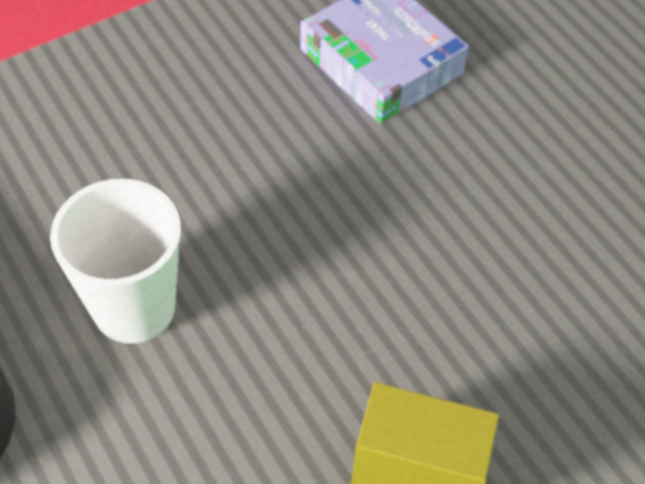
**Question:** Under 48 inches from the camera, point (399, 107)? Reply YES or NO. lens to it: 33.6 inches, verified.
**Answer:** YES

